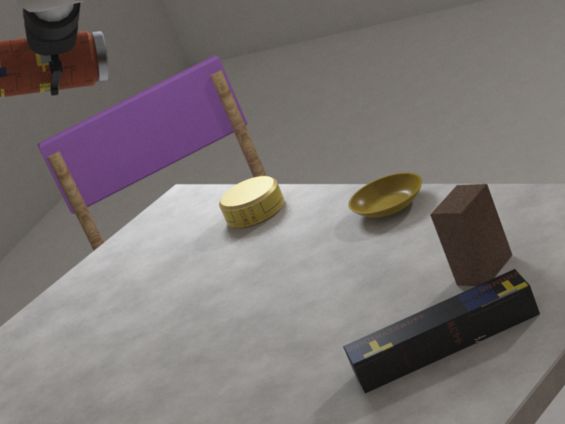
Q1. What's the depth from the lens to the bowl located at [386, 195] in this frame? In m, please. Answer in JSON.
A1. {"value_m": 1.76}

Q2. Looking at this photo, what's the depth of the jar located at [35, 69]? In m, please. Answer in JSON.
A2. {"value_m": 1.74}

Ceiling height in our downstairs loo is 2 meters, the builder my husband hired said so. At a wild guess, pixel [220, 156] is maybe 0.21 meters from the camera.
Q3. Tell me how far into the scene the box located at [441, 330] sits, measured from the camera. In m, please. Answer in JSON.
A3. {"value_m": 1.37}

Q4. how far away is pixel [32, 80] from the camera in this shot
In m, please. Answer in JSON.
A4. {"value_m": 1.75}

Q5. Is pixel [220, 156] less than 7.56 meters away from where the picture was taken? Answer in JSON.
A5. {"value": true}

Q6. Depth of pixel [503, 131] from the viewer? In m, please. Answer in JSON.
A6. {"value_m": 4.16}

